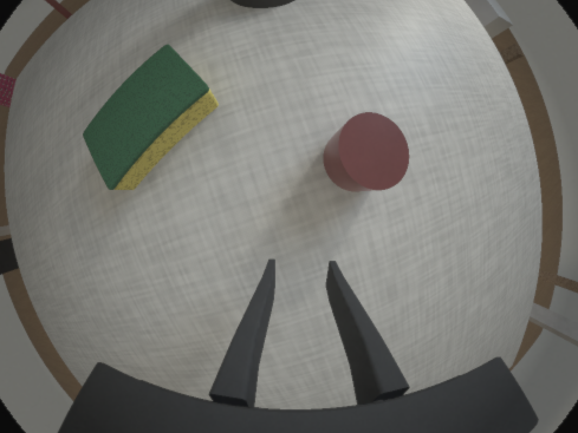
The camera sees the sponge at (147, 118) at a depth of 12.4 cm.
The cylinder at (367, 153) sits 12.9 cm from the camera.
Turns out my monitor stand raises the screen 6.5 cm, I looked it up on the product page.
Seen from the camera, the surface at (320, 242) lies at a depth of 17.8 cm.
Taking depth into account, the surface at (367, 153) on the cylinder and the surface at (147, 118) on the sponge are 16.2 cm apart.
